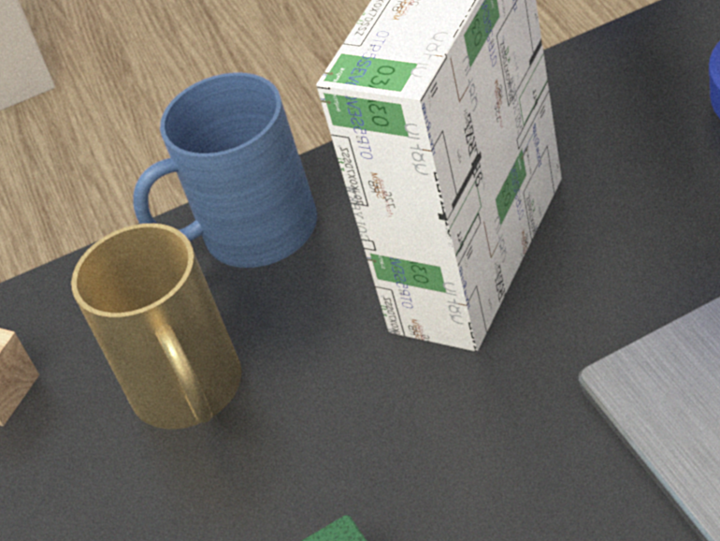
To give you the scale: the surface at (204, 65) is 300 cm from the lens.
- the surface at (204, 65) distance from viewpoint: 300 cm
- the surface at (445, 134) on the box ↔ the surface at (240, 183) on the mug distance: 23.3 cm
